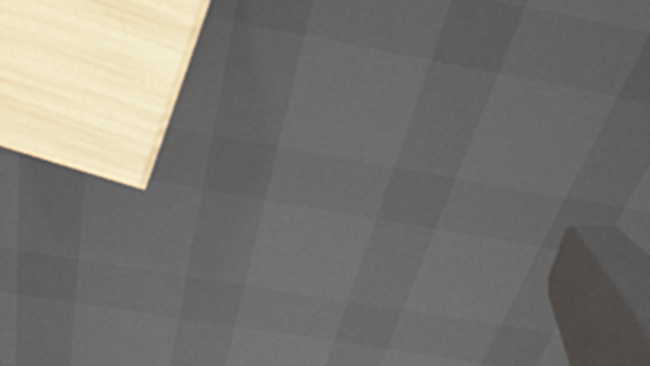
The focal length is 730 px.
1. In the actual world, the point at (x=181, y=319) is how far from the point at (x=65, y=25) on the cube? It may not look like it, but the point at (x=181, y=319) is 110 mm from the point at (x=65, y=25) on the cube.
110 mm
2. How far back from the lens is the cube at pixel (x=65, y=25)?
Roughly 111 mm
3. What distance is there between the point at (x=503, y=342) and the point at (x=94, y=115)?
Roughly 140 mm
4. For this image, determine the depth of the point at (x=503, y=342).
Roughly 212 mm
